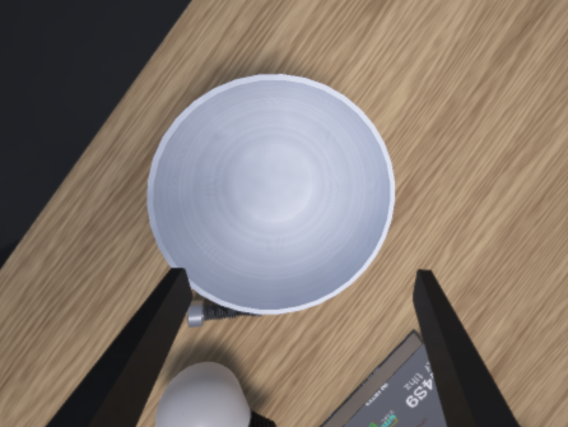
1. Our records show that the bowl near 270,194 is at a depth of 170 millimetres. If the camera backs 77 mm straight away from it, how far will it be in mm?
247
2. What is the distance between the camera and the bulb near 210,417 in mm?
162
